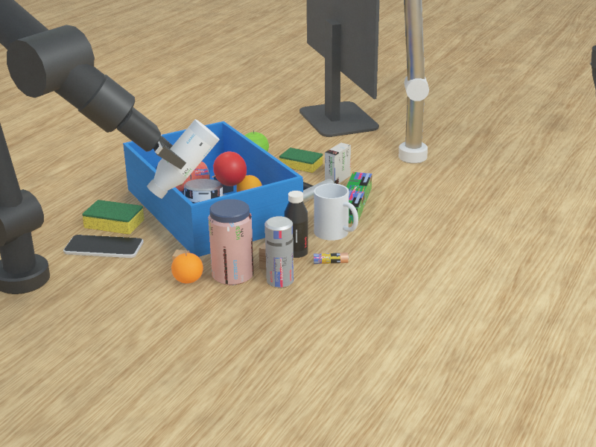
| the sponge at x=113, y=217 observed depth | 1.97 metres. |
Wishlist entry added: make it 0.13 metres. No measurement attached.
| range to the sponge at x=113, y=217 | 1.97 metres. |
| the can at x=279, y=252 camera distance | 1.73 metres. |
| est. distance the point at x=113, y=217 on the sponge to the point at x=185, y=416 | 0.66 metres. |
